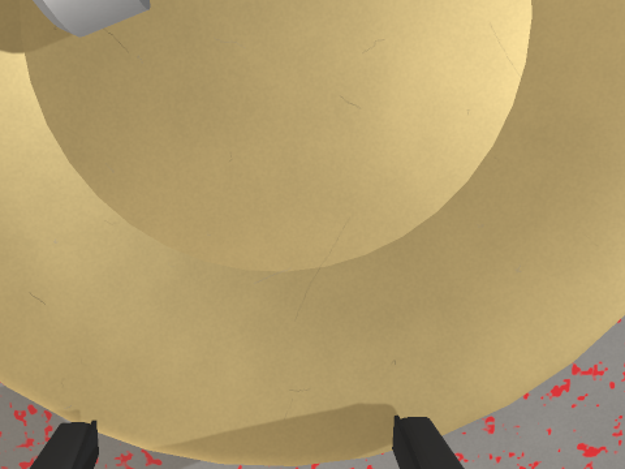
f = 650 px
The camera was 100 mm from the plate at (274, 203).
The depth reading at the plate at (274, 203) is 100 mm.
